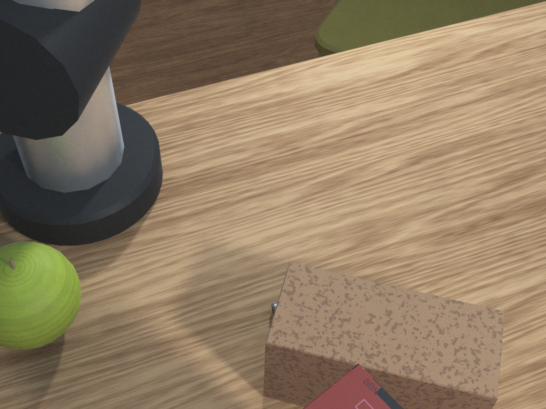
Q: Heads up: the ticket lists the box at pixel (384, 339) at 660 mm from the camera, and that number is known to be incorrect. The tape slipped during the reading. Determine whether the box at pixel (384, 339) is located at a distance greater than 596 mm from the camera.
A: no
